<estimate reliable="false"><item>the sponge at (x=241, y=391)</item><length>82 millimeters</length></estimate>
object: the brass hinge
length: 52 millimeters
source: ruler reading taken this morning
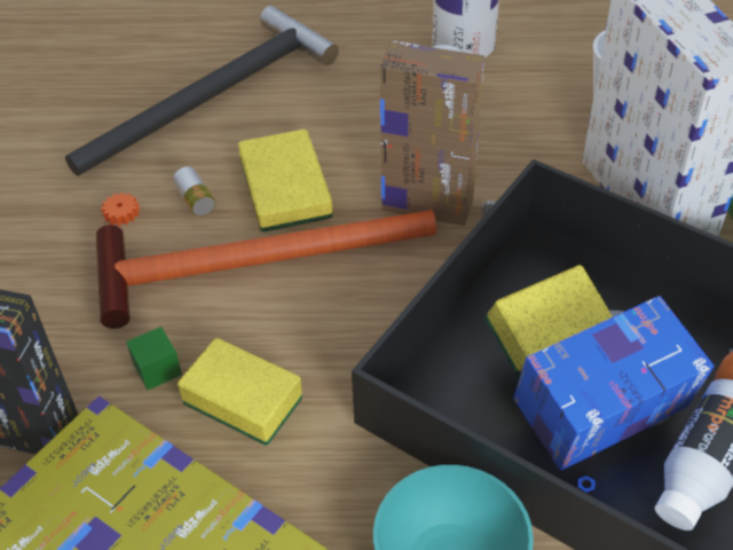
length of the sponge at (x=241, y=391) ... 94 millimeters
